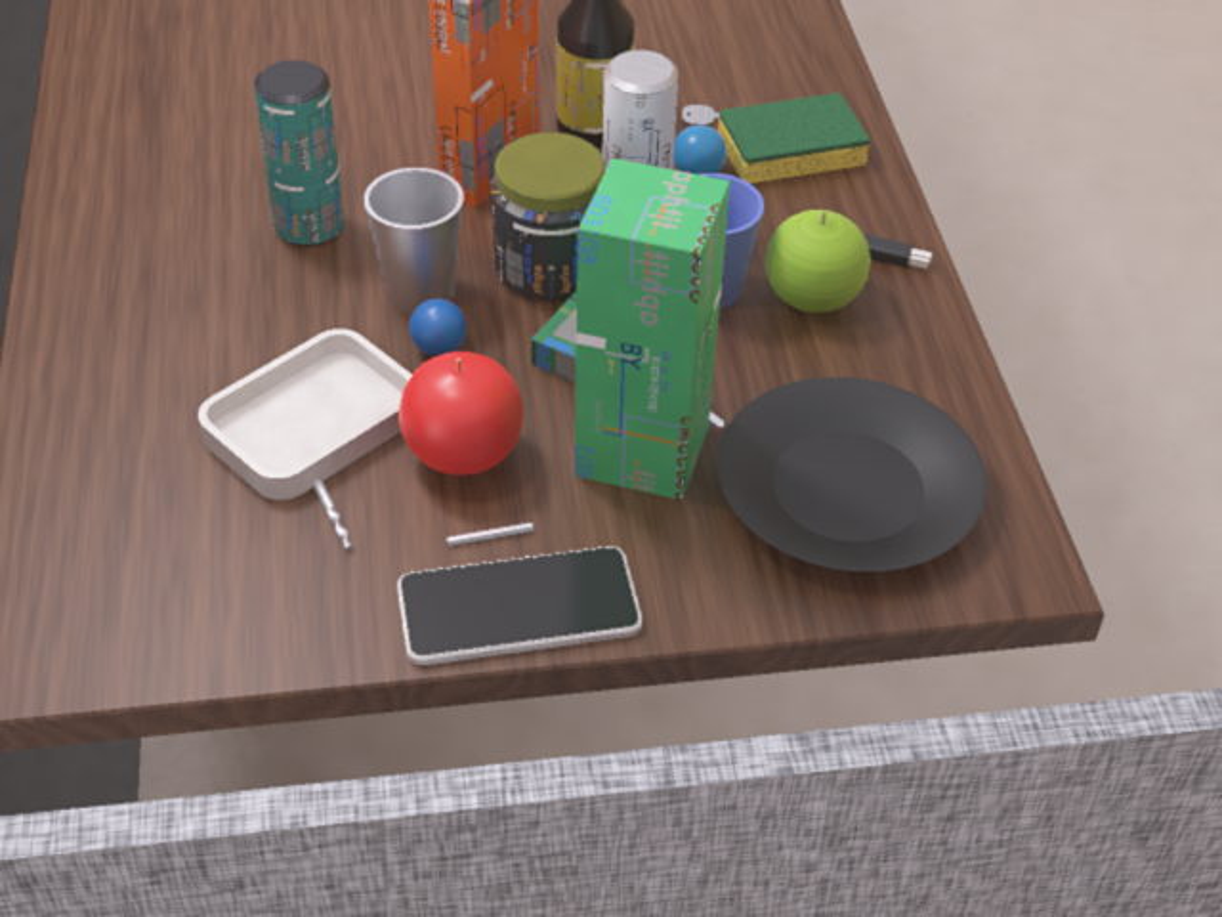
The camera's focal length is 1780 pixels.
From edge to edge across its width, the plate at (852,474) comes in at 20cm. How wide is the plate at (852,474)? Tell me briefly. Edge to edge, the plate at (852,474) spans 20cm.
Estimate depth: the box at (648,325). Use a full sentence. The distance from the camera to the box at (648,325) is 122.6cm.
